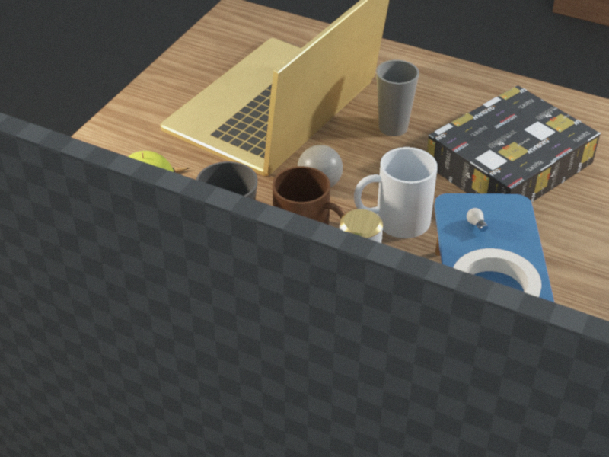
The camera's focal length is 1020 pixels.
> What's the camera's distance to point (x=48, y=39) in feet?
Point (x=48, y=39) has a depth from the camera of 9.7 ft.
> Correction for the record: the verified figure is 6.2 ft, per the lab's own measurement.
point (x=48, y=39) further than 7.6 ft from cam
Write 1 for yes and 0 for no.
0
